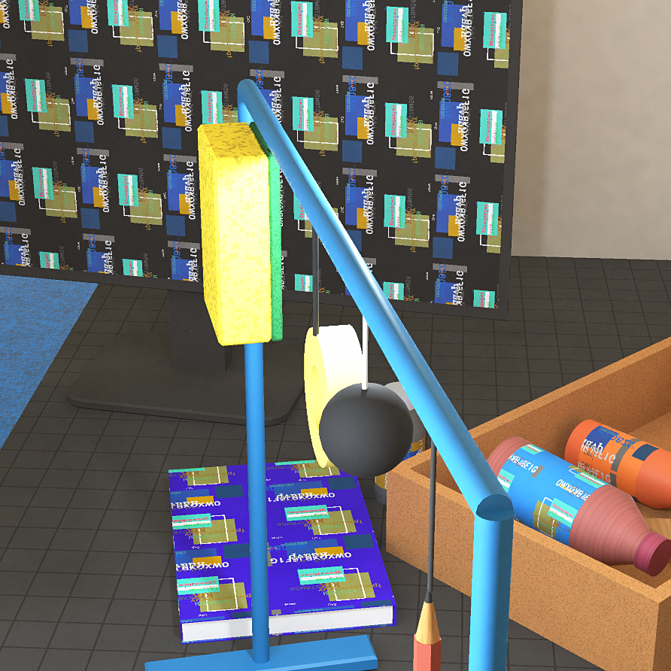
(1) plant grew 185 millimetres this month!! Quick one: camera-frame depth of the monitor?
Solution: Roughly 1438 millimetres.
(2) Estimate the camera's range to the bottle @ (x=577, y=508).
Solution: Roughly 1134 millimetres.
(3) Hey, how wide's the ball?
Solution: Roughly 39 millimetres.
